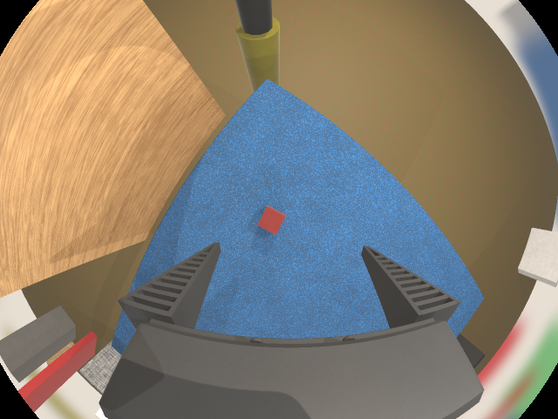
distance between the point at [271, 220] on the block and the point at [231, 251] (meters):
0.098
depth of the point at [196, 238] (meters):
0.329
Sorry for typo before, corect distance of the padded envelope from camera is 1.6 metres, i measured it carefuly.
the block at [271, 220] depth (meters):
0.294
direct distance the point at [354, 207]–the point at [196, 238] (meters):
0.282
